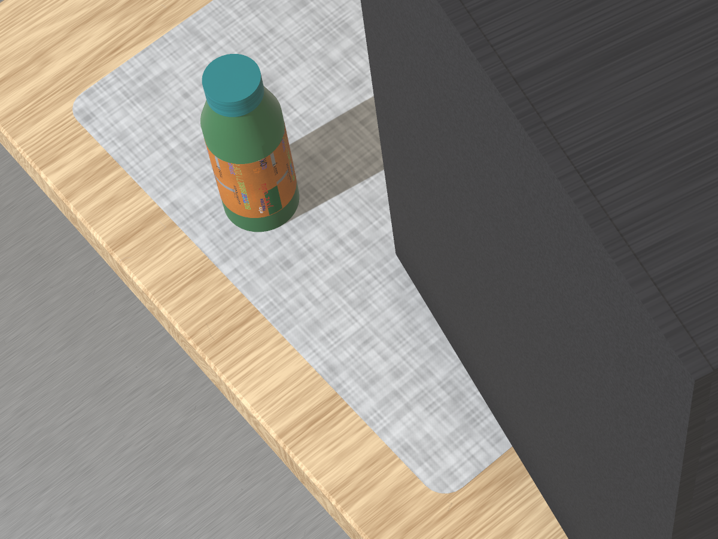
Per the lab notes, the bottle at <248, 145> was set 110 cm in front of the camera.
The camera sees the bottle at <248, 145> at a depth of 110 cm.
